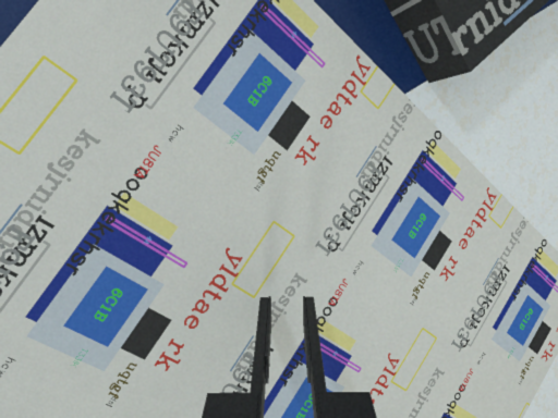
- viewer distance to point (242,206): 151 mm.
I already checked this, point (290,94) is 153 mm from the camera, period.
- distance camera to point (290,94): 153 mm.
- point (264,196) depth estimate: 154 mm.
